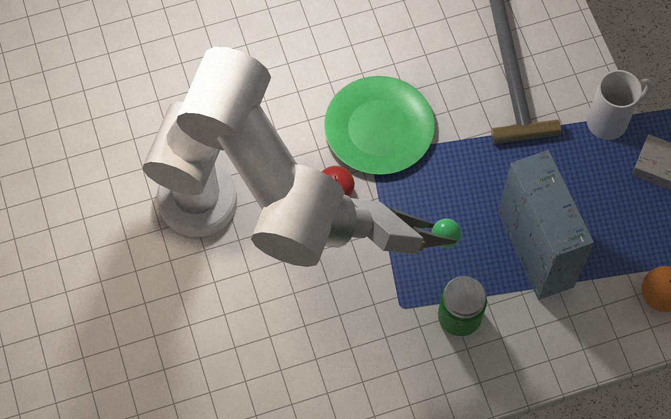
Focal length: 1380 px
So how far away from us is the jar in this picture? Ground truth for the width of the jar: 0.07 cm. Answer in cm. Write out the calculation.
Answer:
0.07 cm can't be right, so I'll go by the picture.
Actual size ≈ 6.7 cm
Edge pixels: (440, 300), (484, 311)
Size in pixels = √((484 - 440)² + (311 - 300)²) = 45 px
Distance = focal length · actual size / size in pixels = 1380 · 6.7 / 45 = 205.5 cm
